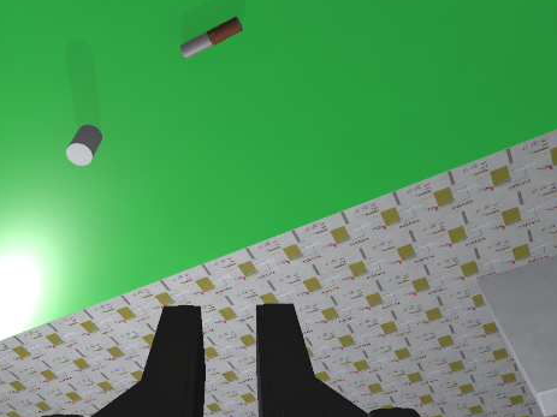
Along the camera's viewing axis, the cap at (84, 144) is 34.7 centimetres out.
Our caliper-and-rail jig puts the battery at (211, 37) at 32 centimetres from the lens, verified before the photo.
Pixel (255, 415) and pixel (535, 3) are 219.7 centimetres apart.
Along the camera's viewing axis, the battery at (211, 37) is 32 centimetres out.
